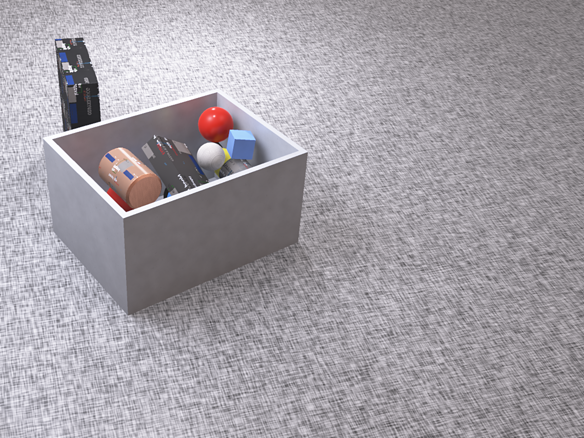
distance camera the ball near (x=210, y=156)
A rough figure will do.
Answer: The camera is 1.6 m from the ball near (x=210, y=156).
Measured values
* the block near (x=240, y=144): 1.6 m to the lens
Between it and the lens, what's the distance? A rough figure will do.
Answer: 1.6 m, as you mentioned.
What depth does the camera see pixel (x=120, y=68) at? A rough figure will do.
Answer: 2.2 m.
